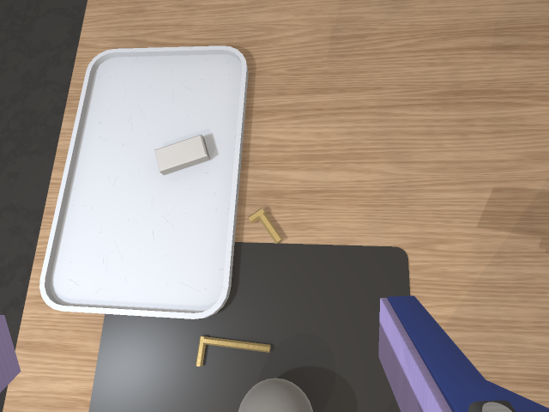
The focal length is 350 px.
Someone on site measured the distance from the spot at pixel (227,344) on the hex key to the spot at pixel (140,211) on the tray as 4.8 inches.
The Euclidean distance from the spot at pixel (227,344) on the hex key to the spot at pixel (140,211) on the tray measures 4.8 inches.
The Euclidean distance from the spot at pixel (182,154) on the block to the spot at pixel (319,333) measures 6.6 inches.
